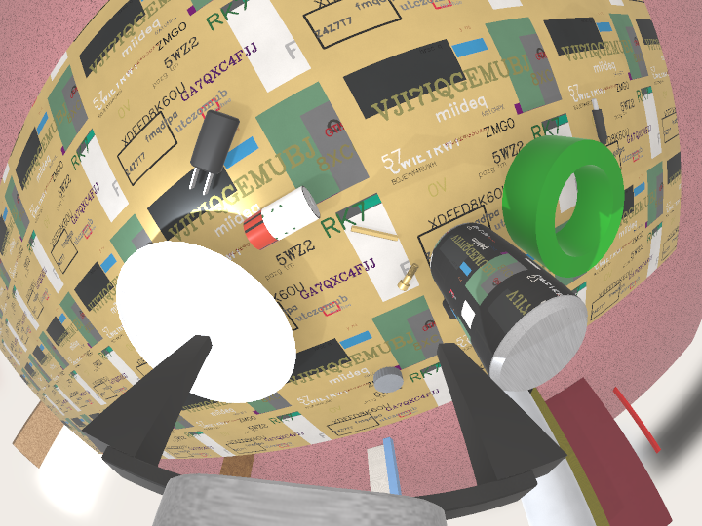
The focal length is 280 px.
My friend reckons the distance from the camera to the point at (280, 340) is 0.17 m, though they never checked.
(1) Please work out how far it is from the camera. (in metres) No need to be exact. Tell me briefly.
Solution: Depth: 0.23 m.
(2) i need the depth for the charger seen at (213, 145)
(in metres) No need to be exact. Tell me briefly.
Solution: Maybe 0.16 m.
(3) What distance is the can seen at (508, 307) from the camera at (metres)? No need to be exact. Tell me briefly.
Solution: The depth is 0.12 m.
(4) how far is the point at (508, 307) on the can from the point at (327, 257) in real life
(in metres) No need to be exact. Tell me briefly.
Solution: approx 0.14 m
